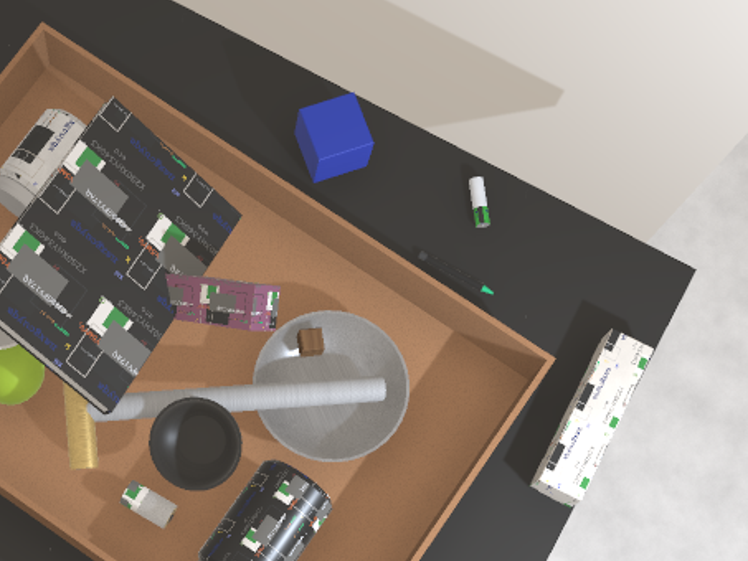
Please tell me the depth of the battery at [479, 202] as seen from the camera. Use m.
1.43 metres
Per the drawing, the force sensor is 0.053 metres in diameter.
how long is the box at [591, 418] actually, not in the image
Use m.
0.18 metres
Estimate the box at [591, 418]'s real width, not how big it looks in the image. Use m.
0.05 metres
